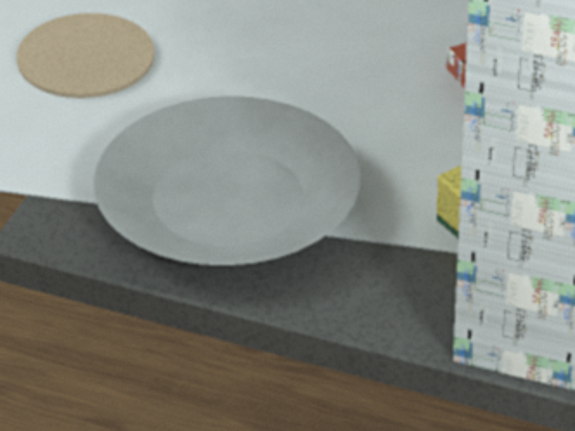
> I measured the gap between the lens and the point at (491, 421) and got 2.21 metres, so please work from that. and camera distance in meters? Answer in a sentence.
The point at (491, 421) is at a depth of 2.21 metres.
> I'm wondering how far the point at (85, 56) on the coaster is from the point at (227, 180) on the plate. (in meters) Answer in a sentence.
A straight line from the point at (227, 180) on the plate to the point at (85, 56) on the coaster would be 0.15 metres long.
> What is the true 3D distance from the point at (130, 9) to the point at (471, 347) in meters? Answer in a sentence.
A straight line from the point at (130, 9) to the point at (471, 347) would be 0.38 metres long.
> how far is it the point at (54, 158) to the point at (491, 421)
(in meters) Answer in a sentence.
The distance from the point at (54, 158) to the point at (491, 421) is 0.93 metres.
